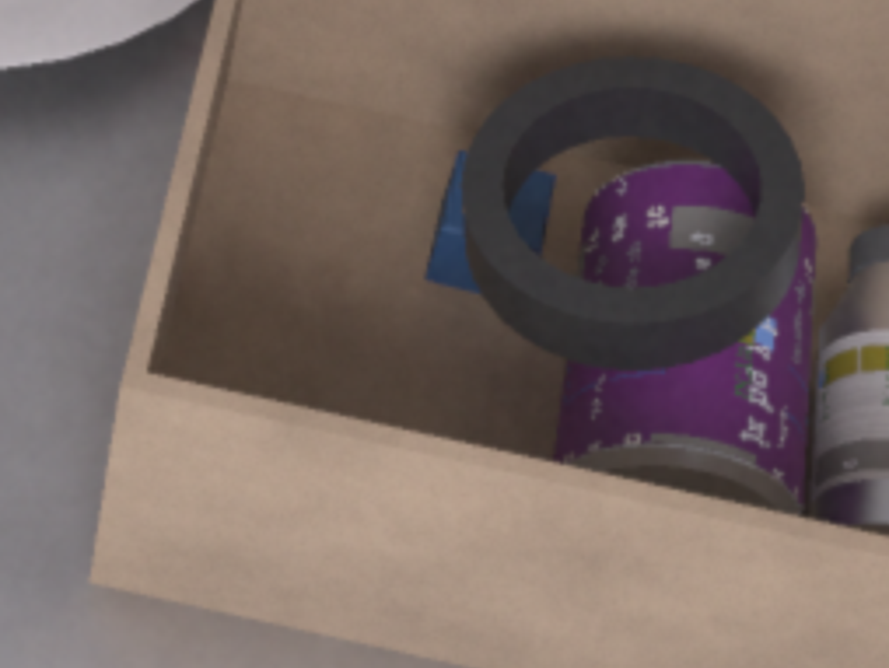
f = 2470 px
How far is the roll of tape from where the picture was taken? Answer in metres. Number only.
0.705

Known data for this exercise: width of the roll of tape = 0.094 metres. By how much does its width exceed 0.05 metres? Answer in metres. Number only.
0.044

